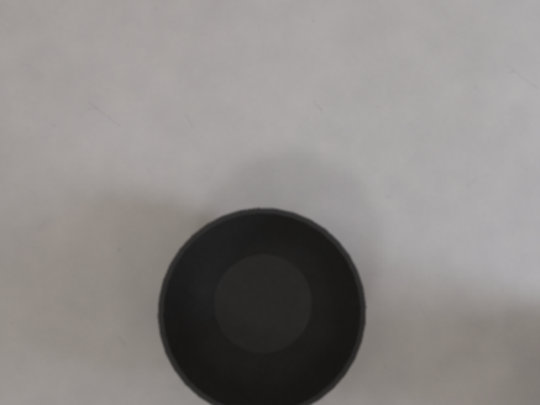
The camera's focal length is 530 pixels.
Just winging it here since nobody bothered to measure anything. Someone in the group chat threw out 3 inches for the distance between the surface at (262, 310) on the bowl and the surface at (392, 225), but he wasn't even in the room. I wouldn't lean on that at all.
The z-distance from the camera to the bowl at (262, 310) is 13.2 inches.
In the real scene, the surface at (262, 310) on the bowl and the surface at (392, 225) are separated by 3.9 inches, point to point.
